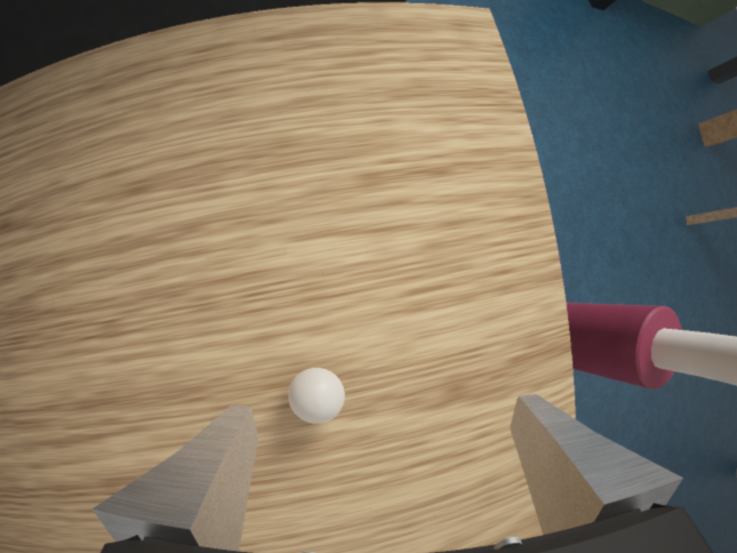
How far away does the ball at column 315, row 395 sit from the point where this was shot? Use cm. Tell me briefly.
It's roughly 25 cm from the lens.
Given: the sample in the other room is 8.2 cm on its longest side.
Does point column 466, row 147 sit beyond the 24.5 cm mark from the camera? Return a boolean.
True
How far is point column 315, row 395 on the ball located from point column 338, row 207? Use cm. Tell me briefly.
About 13.9 cm.
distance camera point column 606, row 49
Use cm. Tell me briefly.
Estimated at 153 cm.
